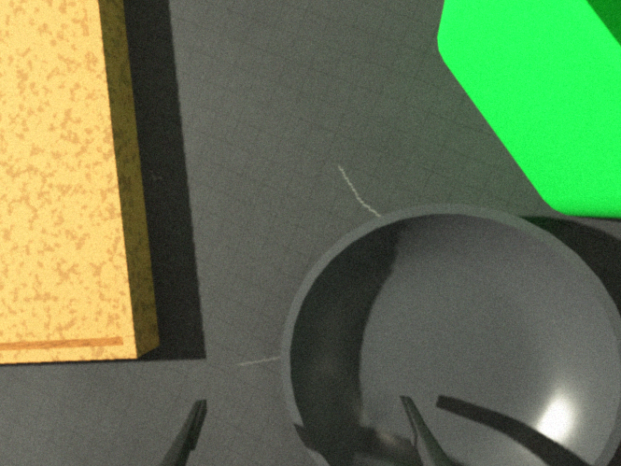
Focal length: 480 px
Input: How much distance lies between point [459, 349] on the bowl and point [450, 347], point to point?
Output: 0.3 cm
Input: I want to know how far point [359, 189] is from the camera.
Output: Its depth is about 16.3 cm.
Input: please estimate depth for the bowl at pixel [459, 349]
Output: Around 15.5 cm.
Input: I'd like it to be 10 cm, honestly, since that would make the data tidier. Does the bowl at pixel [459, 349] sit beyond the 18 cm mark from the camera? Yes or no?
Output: No.
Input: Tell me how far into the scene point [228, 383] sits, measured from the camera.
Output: 17.5 cm from the camera.
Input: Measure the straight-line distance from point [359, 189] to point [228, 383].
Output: It comes to 8.6 cm.
